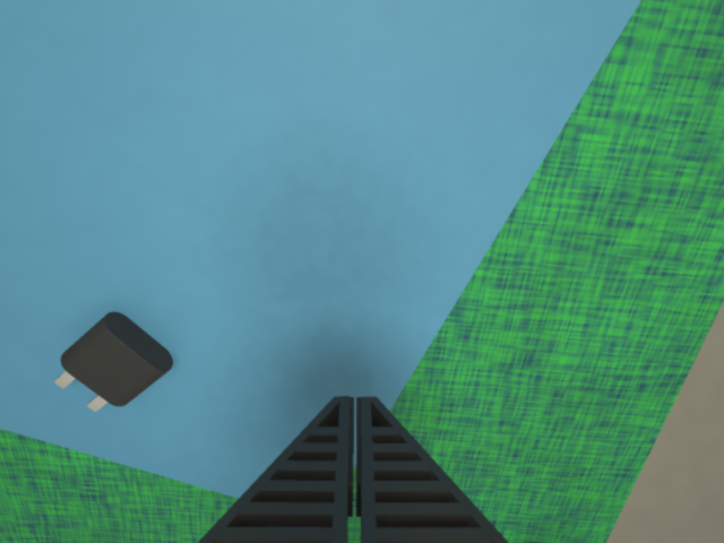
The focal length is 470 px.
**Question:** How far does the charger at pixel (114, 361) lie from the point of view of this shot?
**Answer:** ~24.8 cm

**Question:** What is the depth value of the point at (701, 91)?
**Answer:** ~21.2 cm

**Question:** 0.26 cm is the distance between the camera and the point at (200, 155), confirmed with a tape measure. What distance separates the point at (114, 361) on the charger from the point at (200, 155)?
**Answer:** ~11.9 cm

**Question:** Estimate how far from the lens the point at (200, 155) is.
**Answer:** About 22.1 cm, going by the photo. Is 0.26 cm a typo?

